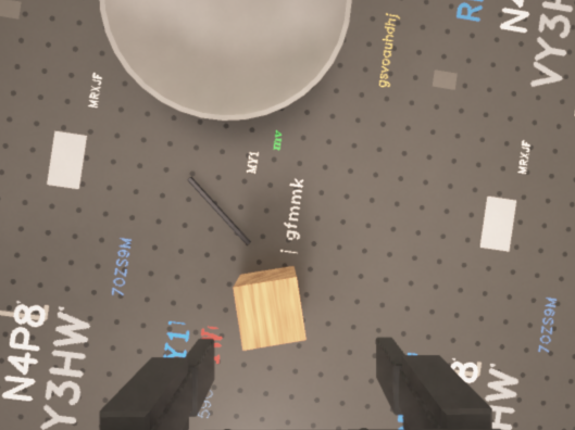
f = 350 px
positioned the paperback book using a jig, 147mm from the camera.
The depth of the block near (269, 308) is 206mm.
